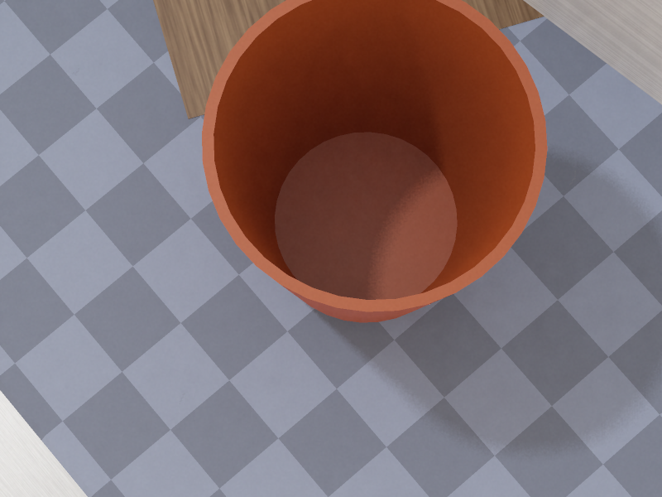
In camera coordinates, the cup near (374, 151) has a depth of 56 cm.
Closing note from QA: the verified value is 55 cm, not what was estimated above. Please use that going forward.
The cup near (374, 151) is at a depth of 55 cm.
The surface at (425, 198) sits 55 cm from the camera.
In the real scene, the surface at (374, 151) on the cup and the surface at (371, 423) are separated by 8 cm, point to point.
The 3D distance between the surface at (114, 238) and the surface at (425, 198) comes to 9 cm.
